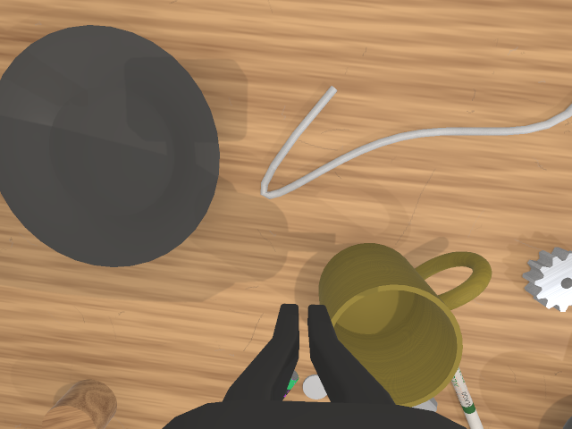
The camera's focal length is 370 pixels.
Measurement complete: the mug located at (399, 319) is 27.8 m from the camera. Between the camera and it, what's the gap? That 27.8 m doesn't fit this picture. I'd estimate 27.8 cm.
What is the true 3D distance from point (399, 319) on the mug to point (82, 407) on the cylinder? 25.1 cm.
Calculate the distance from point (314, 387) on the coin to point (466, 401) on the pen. 11.7 cm.
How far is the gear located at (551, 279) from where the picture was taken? 25.5 cm.
